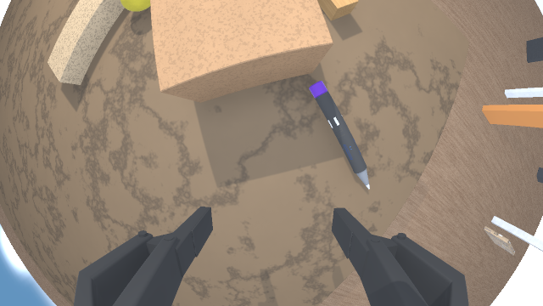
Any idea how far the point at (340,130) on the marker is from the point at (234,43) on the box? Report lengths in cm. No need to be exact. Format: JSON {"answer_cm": 14}
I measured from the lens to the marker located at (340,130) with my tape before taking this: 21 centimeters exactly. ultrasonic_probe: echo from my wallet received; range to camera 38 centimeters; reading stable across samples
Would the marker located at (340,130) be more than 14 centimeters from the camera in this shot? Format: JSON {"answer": true}
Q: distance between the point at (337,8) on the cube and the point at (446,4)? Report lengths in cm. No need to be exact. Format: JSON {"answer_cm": 152}
